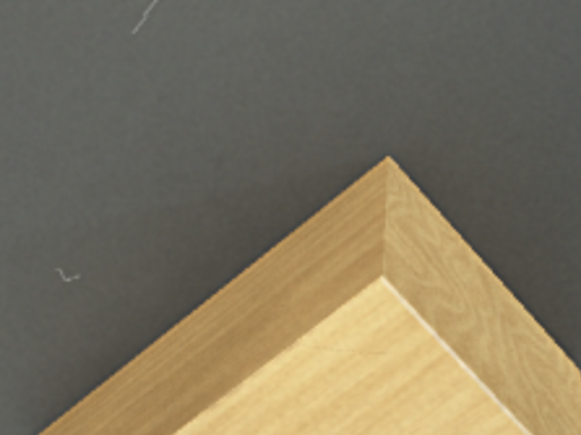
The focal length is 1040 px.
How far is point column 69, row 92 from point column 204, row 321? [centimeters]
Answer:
4 centimeters
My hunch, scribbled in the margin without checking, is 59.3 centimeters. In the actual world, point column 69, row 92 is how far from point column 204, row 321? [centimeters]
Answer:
4 centimeters
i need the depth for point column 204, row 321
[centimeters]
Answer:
16.2 centimeters
